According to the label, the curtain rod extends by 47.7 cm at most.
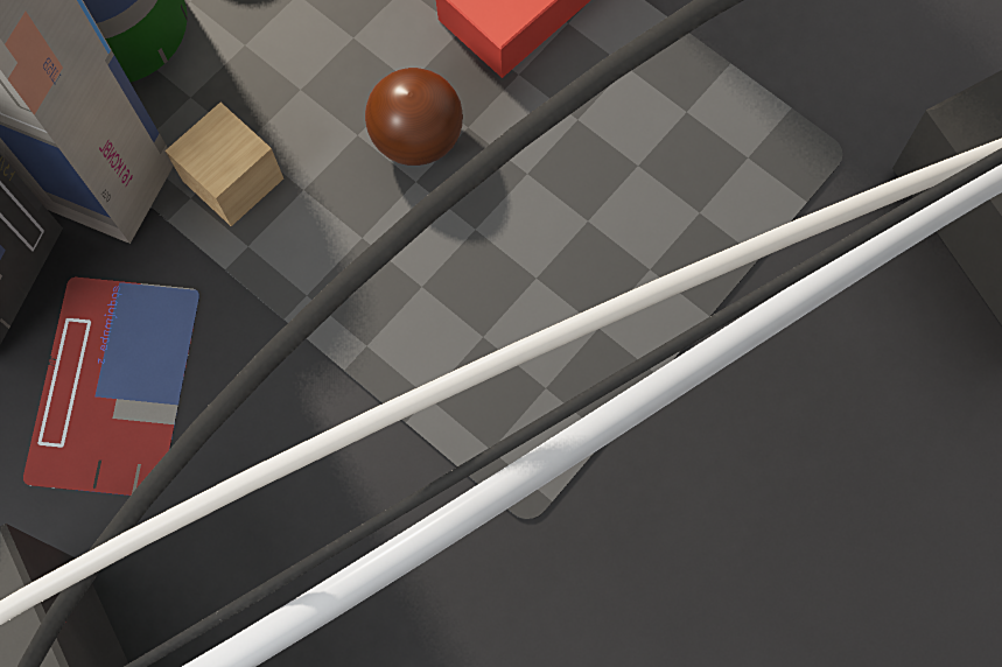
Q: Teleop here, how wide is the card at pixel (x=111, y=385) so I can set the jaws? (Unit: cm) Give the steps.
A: Depth ≈ 55.9 cm
Opposite edges: (47, 374), (178, 400)
Apparent size = √((178 - 47)² + (400 - 374)²) = 134 px
Focal length ≈ 1410 px
Real size = depth · apparent size / focal length = 55.9 · 134 / 1410 = 5.3 cm
